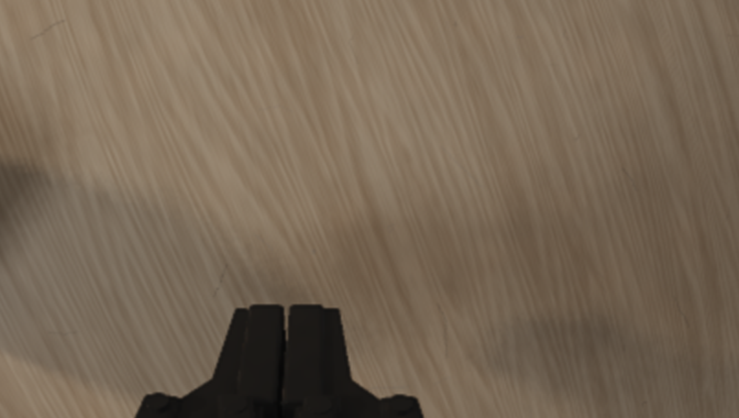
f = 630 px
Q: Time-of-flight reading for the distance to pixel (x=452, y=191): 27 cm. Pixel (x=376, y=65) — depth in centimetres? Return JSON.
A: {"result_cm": 25.4}
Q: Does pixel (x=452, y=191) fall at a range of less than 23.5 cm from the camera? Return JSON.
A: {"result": false}
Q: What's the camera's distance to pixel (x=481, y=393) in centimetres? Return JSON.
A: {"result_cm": 28.9}
